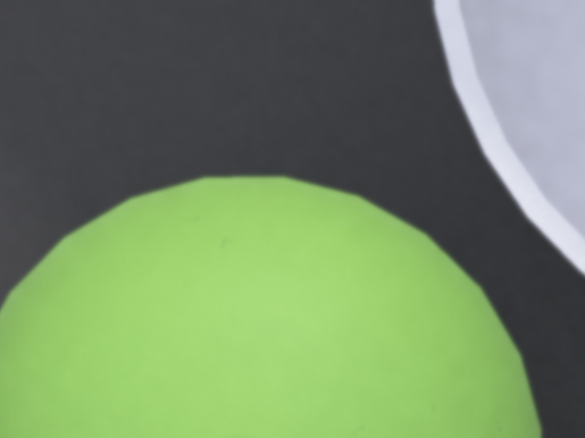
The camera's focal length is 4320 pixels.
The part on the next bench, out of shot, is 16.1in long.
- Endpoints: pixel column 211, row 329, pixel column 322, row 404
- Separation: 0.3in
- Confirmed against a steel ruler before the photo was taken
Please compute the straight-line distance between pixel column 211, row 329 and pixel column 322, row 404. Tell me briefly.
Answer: It comes to 0.3in.
